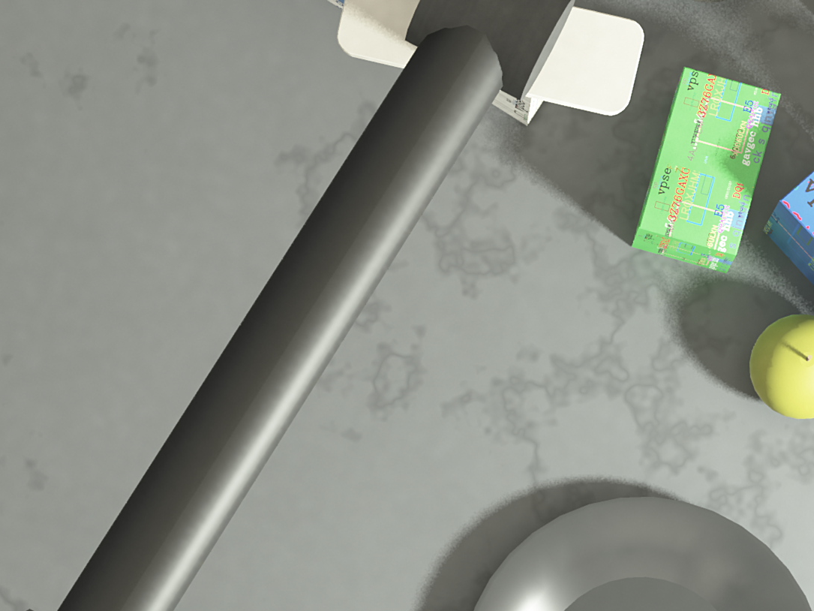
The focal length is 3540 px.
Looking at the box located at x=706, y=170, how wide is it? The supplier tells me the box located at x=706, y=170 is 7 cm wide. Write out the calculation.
Real span ≈ 7.0 cm (as stated)
So the width is 7.0 cm.
